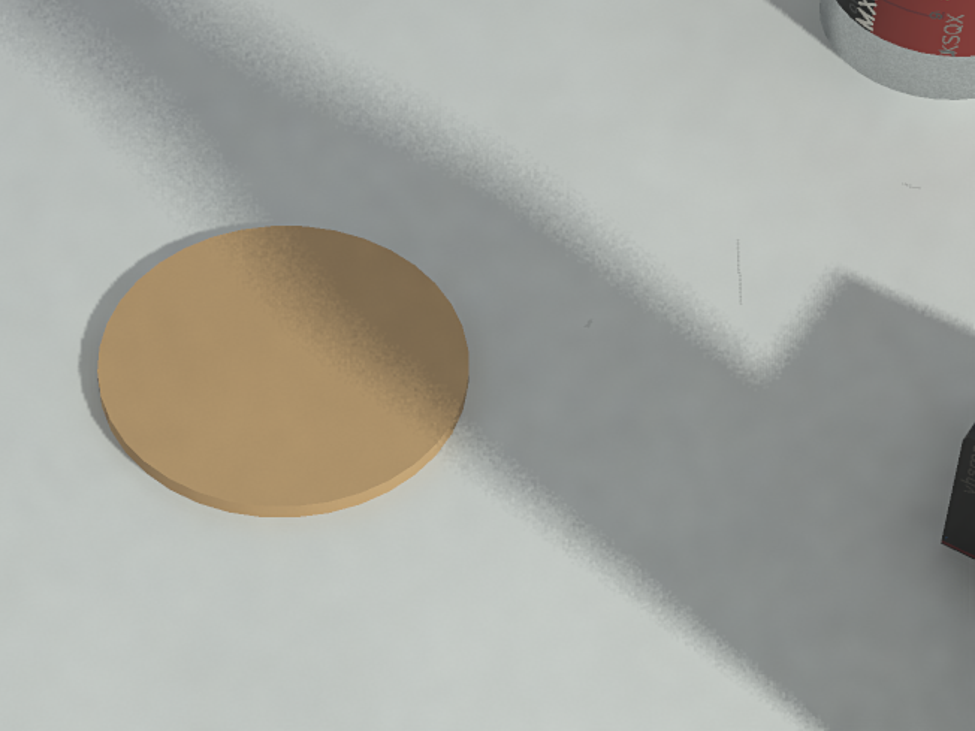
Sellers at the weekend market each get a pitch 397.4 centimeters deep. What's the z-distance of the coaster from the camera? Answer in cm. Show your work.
Actual size ≈ 8.5 cm
Edges: (97, 371), (467, 371)
Size in the image = 467 − 97 = 370 px
Focal length ≈ 3300 px
Depth = focal length × actual size ÷ size in the image = 3300 × 8.5 ÷ 370 = 75.8 cm
